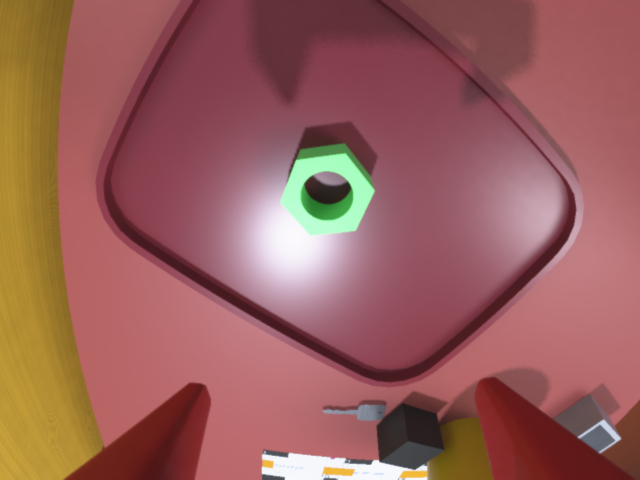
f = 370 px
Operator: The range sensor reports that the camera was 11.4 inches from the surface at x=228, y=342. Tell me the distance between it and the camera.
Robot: The range from the camera to the surface at x=228, y=342 is 11.4 inches.
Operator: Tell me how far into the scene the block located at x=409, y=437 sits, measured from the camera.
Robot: The block located at x=409, y=437 sits 11.2 inches from the camera.
